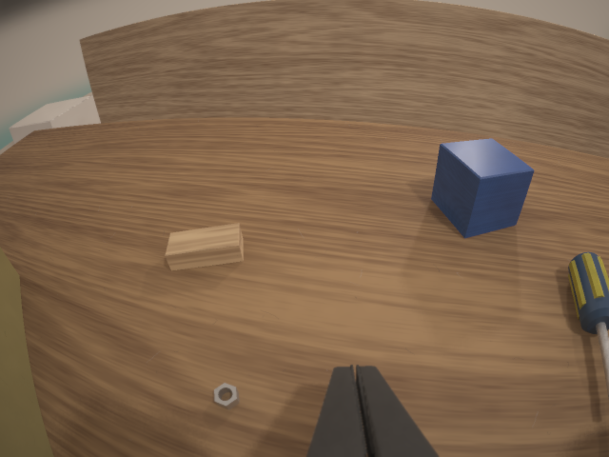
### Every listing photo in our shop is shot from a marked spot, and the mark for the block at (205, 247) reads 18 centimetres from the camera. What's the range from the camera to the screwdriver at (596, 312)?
The camera is 12 centimetres from the screwdriver at (596, 312).

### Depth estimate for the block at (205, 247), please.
From what you told me, 18 centimetres.

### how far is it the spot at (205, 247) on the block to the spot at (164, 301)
4 centimetres

